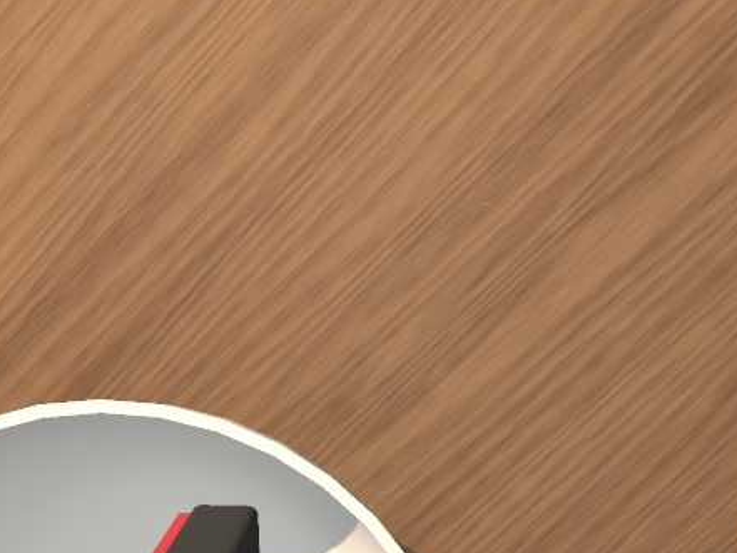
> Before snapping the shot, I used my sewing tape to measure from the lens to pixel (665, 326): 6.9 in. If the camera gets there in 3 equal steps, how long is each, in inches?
2.3 in
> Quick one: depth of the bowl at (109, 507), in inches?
7.8 in
